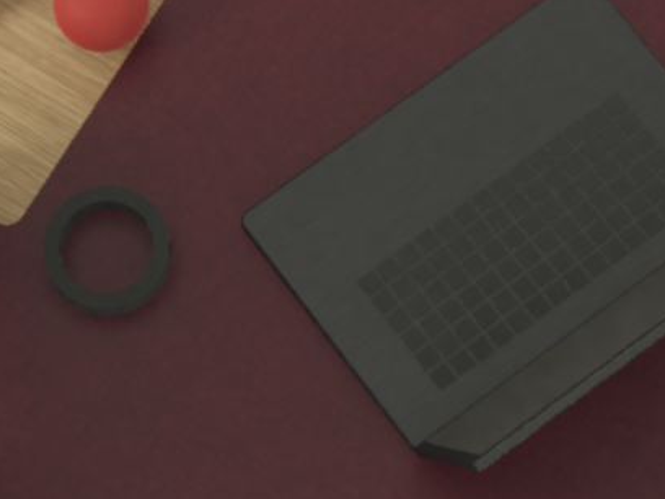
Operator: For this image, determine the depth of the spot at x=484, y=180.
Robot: approximately 7.5 ft
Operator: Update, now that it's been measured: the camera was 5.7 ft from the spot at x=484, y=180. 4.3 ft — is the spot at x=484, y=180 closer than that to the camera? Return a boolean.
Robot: false
